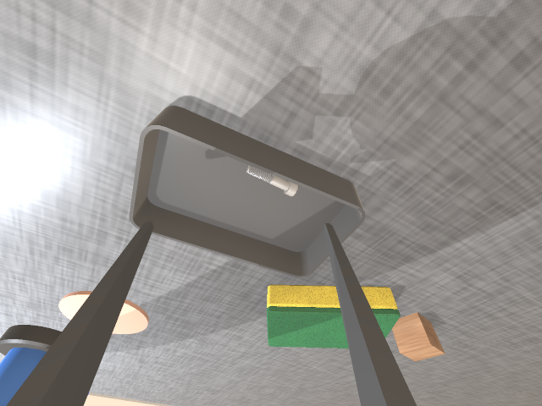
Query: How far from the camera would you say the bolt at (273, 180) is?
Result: 149 millimeters
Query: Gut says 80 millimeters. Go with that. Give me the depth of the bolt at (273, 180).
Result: 149 millimeters
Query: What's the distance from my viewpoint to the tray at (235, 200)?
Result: 169 millimeters
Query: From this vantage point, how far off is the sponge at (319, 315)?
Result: 216 millimeters
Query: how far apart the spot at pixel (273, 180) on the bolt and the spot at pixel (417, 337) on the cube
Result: 231 millimeters
